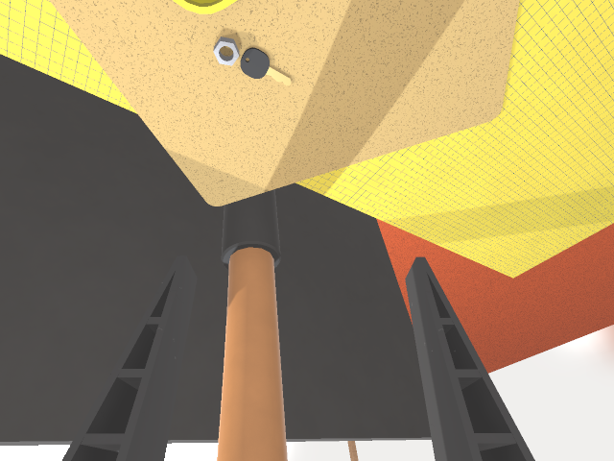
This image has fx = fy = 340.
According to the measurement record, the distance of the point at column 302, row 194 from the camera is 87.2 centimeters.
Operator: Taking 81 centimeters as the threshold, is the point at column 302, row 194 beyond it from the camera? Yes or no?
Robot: Yes
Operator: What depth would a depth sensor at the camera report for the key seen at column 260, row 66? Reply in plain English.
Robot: That's 28.8 centimeters.
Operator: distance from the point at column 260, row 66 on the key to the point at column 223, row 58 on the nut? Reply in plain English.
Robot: Straight line: 3.1 centimeters.
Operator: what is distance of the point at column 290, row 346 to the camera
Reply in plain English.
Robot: The depth is 57 centimeters.
